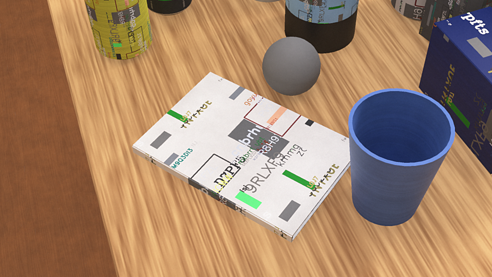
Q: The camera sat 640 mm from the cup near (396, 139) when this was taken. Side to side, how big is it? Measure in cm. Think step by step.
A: Depth: about 64.0 cm, as given
Edge pixels: (348, 131), (433, 178)
Apparent size = sqrt((433 - 348)^2 + (178 - 131)^2) = 97 px
Focal length: about 670 px
Physical size = depth * apparent size / focal length = 64.0 * 97 / 670 = 9.3 cm
